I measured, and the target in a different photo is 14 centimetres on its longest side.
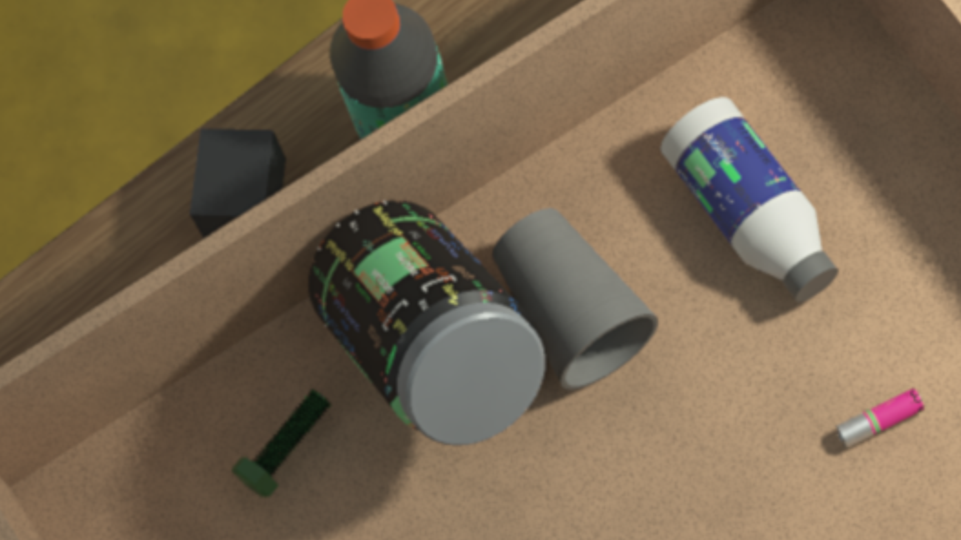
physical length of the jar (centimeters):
15
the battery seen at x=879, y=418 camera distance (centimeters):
154
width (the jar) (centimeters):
9
